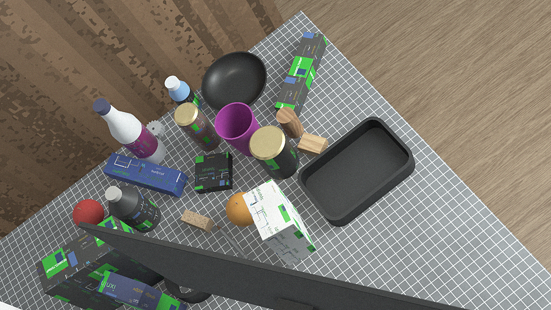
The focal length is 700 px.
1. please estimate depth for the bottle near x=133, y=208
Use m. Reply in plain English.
1.38 m or so.
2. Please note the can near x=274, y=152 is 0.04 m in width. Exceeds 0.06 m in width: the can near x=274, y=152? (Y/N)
N
